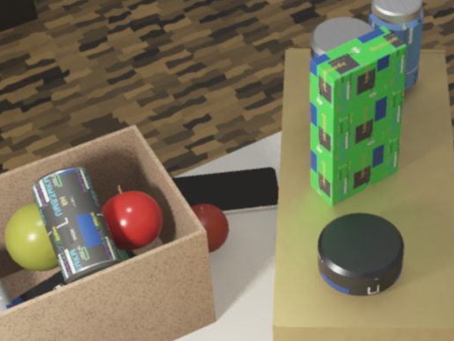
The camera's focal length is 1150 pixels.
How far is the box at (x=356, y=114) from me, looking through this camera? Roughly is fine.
approximately 1.12 m
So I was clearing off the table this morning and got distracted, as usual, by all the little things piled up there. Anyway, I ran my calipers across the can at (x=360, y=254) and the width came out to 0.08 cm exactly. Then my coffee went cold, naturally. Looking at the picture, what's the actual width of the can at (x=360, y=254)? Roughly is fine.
0.08 cm can't be right. It looks like about 0.08 m.
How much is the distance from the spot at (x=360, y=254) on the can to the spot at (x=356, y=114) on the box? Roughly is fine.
approximately 0.14 m
